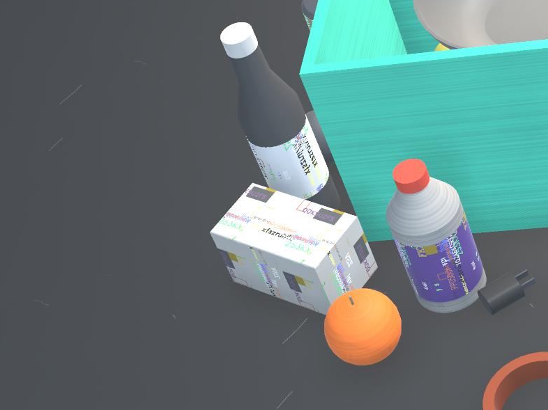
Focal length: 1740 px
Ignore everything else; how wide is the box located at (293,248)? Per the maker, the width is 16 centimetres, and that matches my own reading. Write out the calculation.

Real size = 16.0 cm (from the question)
No estimate is needed, so the answer is 16.0 cm.
